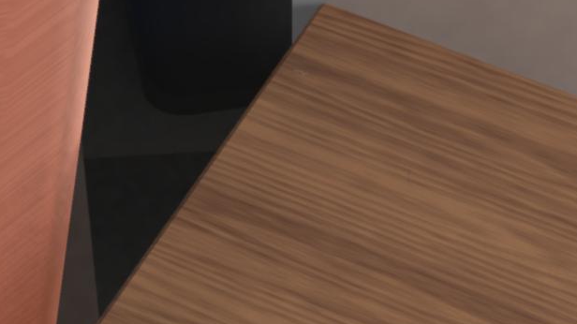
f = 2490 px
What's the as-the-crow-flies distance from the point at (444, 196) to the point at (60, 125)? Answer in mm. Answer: About 434 mm
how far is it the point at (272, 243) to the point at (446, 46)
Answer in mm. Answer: About 97 mm
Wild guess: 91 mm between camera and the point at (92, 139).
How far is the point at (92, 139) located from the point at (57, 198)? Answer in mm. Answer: About 1329 mm
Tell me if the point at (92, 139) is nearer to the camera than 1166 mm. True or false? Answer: False
